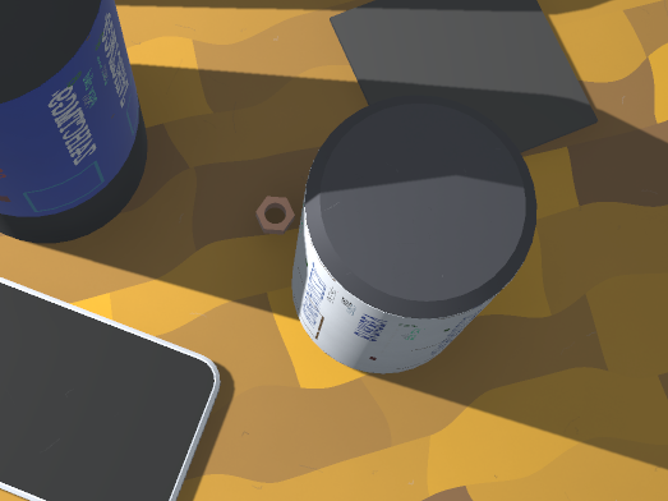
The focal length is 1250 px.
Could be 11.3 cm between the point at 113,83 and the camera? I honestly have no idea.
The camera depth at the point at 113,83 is 37.6 cm.
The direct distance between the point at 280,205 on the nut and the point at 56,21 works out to 18 cm.
